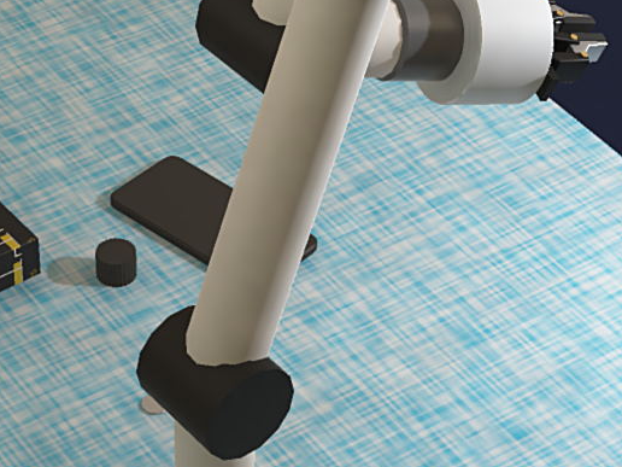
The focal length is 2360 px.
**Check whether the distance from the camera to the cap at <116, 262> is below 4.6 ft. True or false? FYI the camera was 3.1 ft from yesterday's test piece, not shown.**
false

